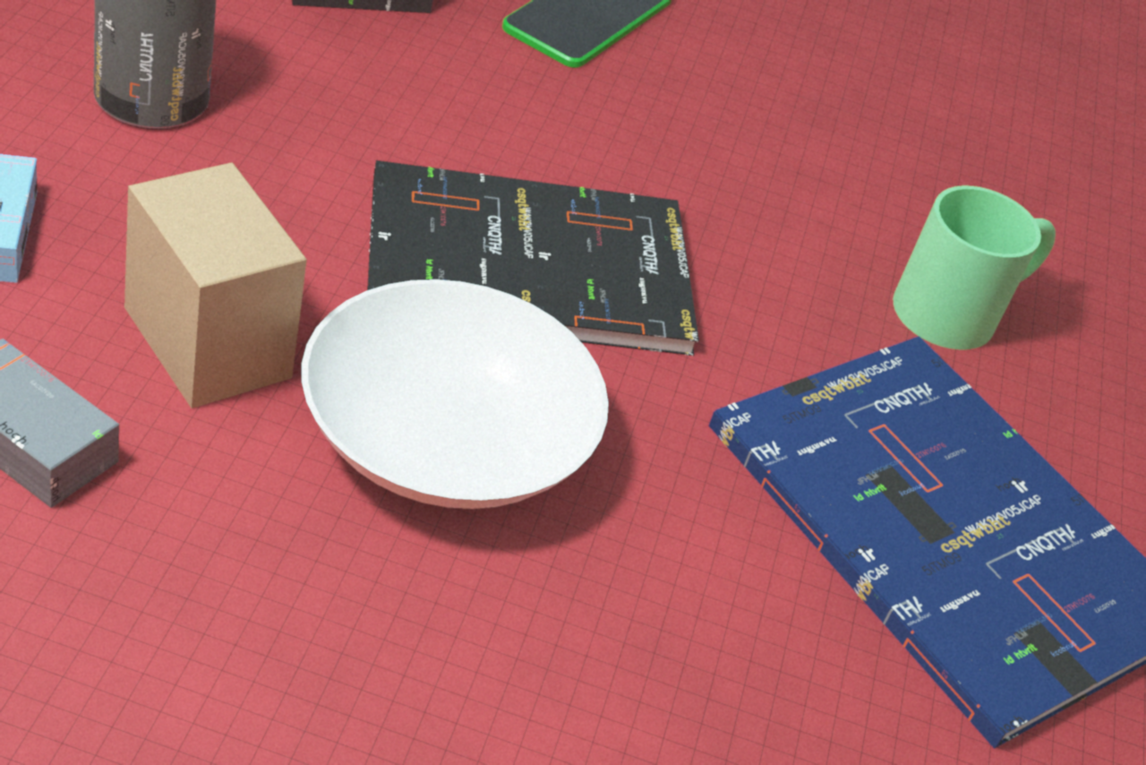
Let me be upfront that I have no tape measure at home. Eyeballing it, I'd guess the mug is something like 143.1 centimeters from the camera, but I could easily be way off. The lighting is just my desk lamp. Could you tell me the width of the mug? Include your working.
Distance ≈ 108.5 cm
Endpoints: (917, 243), (1014, 292)
Size in the image = sqrt((1014 - 917)^2 + (292 - 243)^2) = 109 px
Focal length ≈ 1710 px
True size = distance * size in the image / focal length = 108.5 * 109 / 1710 = 6.9 cm
